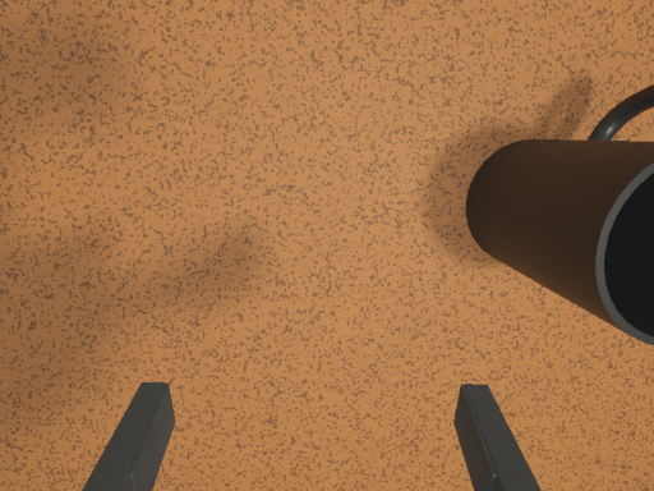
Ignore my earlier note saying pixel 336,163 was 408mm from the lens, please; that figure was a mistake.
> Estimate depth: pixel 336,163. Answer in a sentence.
The scene depth at pixel 336,163 is 260mm.
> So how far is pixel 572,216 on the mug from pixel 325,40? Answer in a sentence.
The segment joining pixel 572,216 on the mug and pixel 325,40 has a length of 148mm.
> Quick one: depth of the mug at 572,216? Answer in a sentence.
The camera is separated from the mug at 572,216 by 176mm.
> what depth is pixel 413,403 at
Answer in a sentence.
The distance from the camera to pixel 413,403 is 297mm.
